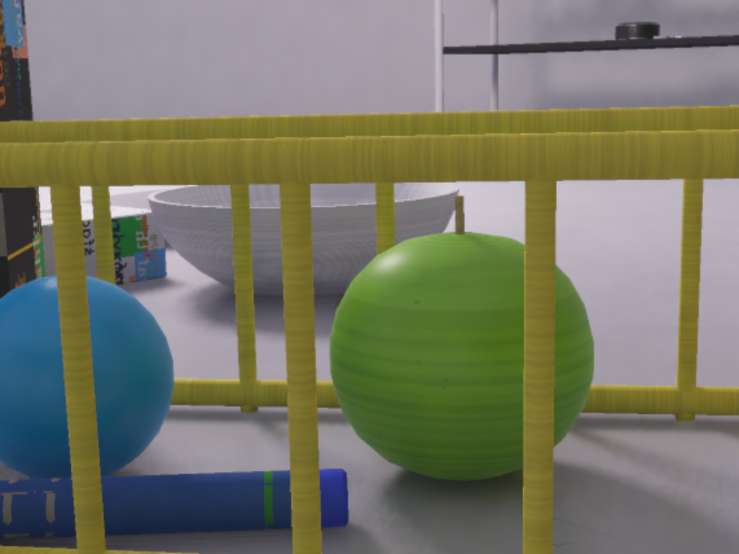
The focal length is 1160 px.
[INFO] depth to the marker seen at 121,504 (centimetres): 27
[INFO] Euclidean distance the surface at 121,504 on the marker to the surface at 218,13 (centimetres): 331.4
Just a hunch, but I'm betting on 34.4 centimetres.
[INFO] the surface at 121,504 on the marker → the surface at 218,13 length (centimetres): 331.4
